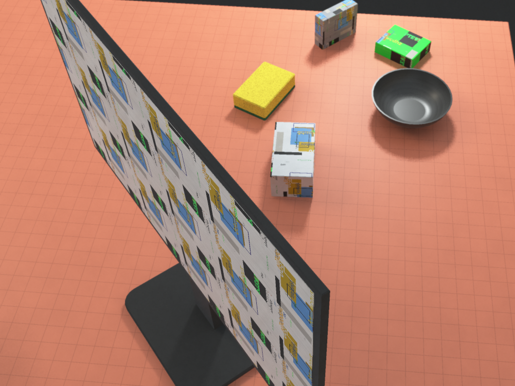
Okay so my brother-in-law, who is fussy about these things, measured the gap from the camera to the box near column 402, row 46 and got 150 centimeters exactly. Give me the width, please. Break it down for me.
Depth: about 150.0 cm (your figure)
Endpoints: (381, 36), (423, 56)
Span in pixels = sqrt((423 - 381)^2 + (56 - 36)^2) = 47 px
Focal length: about 670 px
True span = depth * span in pixels / focal length = 150.0 * 47 / 670 = 10.5 cm
